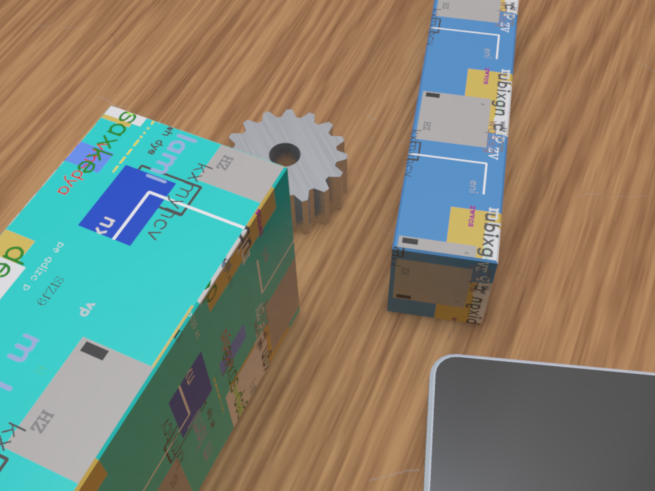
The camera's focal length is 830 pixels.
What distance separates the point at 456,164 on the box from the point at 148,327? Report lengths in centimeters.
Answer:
14.8
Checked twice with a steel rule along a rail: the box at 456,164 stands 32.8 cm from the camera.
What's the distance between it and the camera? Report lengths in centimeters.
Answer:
32.8
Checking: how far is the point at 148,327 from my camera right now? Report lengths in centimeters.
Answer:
23.5
